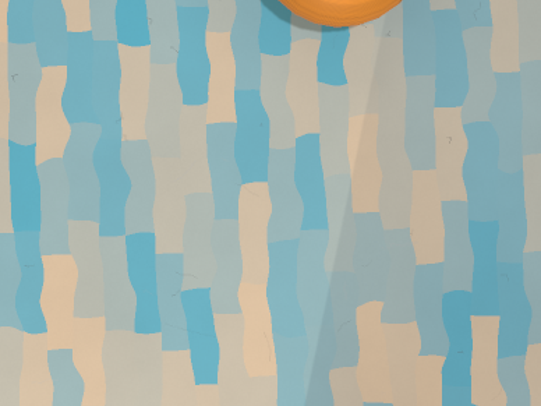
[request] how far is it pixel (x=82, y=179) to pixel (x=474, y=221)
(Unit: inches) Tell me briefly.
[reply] The straight-line distance between pixel (x=82, y=179) and pixel (x=474, y=221) is 6 inches.
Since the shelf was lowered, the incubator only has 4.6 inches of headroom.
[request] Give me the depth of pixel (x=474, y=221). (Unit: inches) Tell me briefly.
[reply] The z-distance from the camera to pixel (x=474, y=221) is 25 inches.
